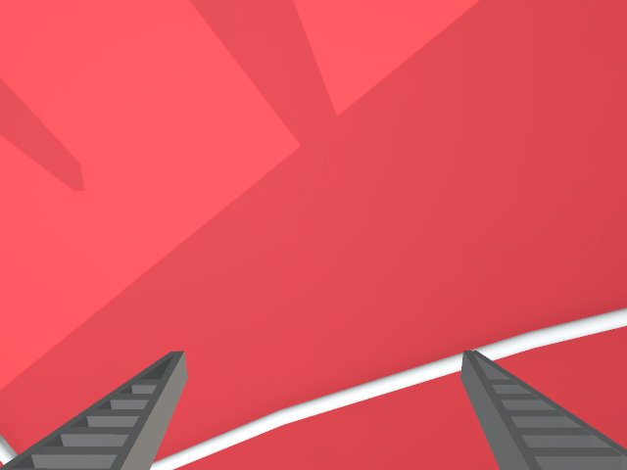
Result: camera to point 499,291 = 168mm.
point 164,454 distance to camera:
205mm
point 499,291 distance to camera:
168mm
